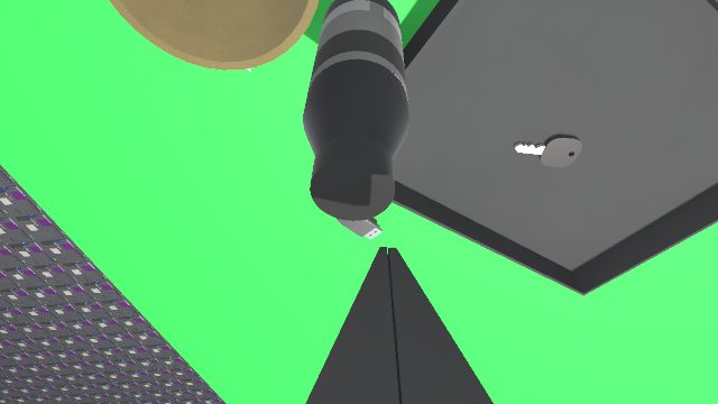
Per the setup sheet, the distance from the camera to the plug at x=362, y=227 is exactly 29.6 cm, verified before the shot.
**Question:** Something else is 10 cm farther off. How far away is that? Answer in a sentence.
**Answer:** That comes to 39.6 cm.

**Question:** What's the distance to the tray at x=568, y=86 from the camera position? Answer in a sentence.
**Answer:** The depth is 22.3 cm.

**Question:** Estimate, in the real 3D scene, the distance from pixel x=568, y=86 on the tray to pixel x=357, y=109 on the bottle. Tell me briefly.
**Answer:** Straight line: 14.5 cm.

